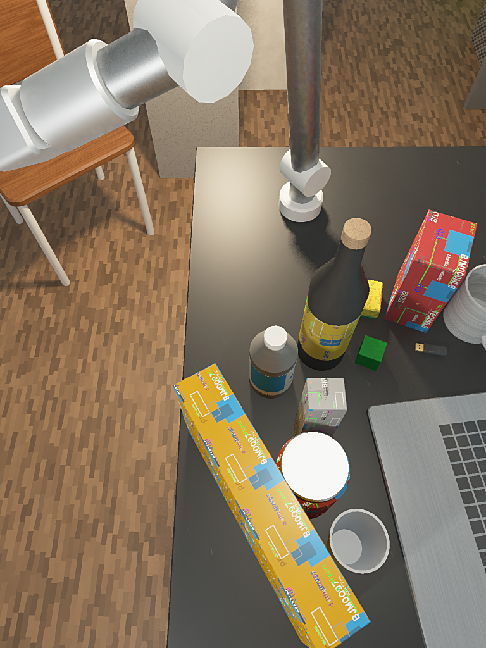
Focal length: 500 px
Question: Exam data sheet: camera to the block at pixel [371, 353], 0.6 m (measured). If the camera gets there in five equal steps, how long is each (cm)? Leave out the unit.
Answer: 12

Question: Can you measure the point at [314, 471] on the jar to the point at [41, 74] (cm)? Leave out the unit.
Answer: 37.8

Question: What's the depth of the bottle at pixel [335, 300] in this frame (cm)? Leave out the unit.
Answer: 48.4

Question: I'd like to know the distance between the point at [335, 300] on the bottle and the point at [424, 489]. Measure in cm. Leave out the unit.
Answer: 23.7

